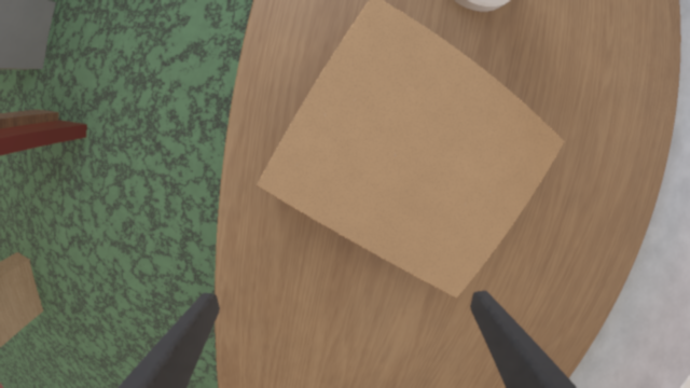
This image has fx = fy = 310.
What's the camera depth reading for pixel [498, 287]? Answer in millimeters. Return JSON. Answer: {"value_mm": 341}
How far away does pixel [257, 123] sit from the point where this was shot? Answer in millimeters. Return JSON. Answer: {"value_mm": 295}
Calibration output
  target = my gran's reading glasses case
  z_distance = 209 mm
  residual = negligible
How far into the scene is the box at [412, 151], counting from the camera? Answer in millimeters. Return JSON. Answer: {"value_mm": 258}
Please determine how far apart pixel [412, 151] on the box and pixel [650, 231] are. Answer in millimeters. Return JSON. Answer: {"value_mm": 533}
